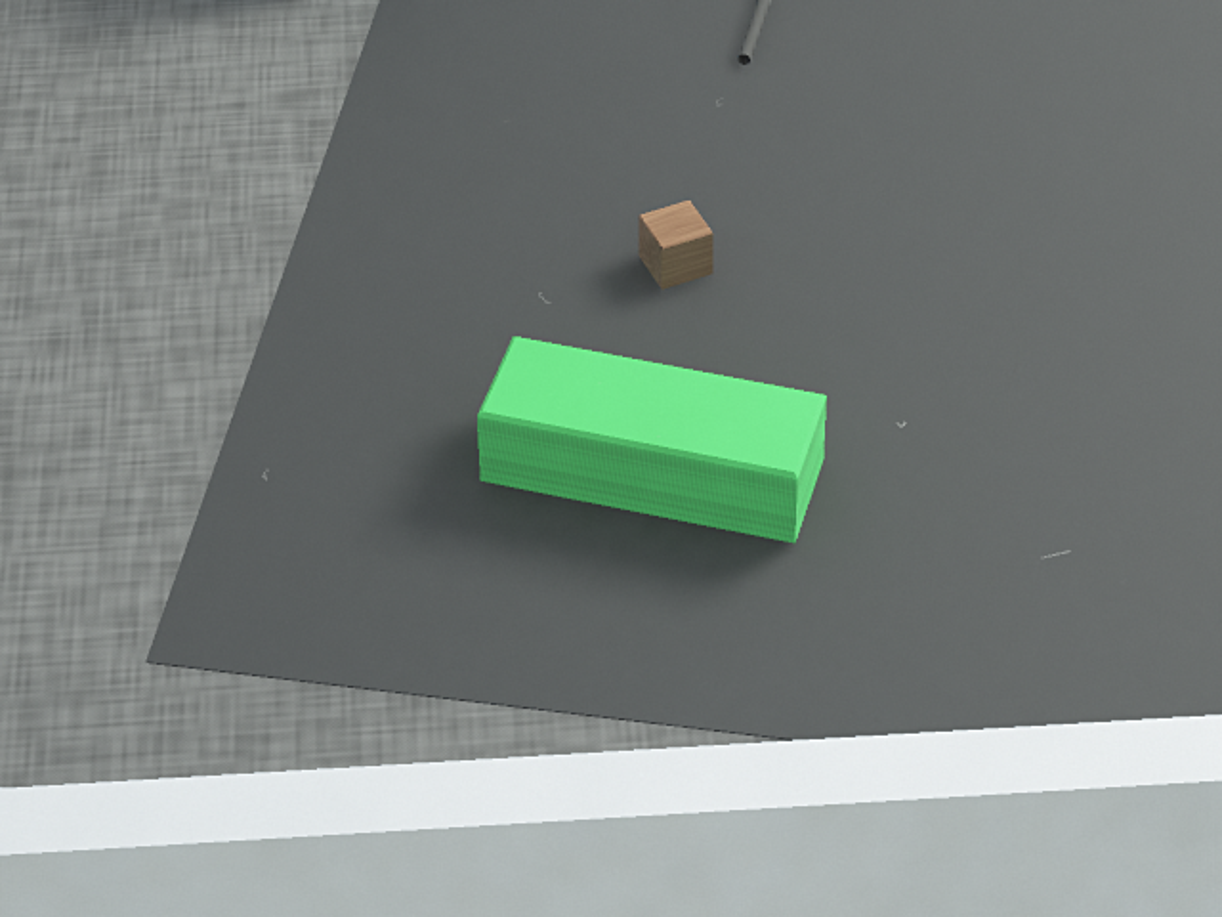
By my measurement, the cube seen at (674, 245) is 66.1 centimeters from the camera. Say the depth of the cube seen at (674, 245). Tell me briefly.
That's 66.1 centimeters.
